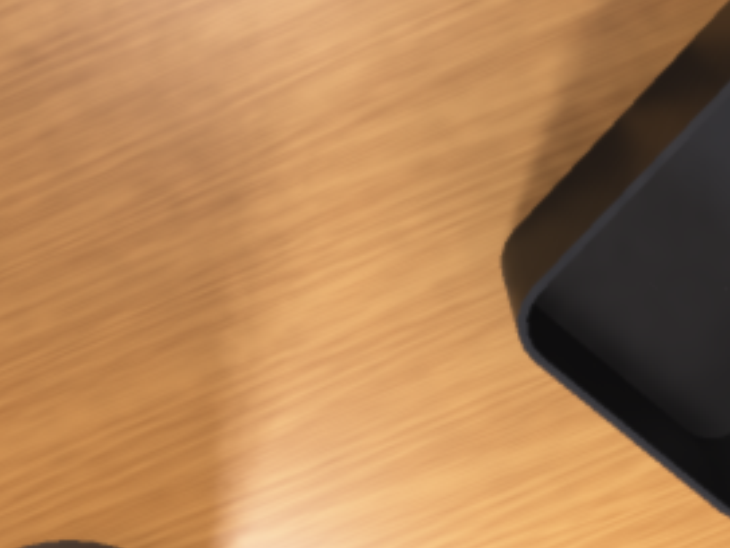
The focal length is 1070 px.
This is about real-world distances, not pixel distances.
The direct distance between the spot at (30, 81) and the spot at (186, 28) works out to 4.2cm.
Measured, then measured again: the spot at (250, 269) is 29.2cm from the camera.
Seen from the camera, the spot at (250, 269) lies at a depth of 29.2cm.
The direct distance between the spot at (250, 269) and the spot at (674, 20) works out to 12.9cm.
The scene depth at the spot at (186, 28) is 27cm.
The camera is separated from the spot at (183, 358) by 30.2cm.
